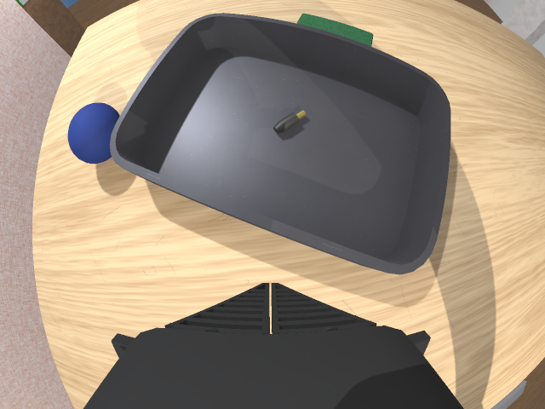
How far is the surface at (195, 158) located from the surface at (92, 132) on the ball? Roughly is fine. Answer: 11 cm
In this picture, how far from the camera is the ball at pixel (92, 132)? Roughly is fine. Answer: 16 cm
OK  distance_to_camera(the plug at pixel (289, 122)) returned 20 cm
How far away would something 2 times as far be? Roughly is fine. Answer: 40 cm
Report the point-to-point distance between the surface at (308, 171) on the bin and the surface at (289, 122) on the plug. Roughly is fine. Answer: 5 cm
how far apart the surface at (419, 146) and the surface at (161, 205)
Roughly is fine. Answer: 28 cm
